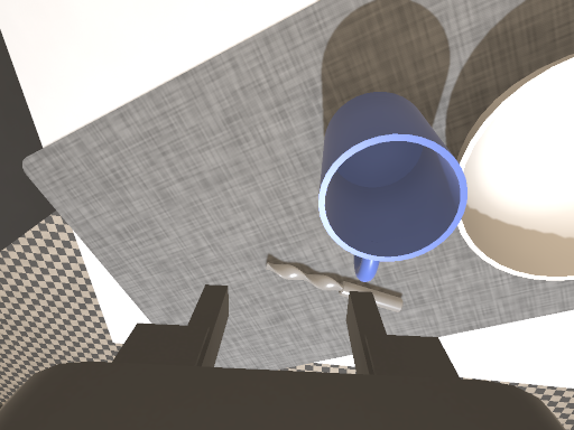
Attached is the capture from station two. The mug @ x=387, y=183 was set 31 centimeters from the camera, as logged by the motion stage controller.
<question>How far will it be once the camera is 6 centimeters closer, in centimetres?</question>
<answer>25 centimeters.</answer>
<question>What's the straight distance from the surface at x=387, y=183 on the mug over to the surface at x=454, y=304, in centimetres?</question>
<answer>Around 16 centimeters.</answer>
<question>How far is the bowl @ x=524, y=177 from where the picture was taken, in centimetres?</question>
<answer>Around 29 centimeters.</answer>
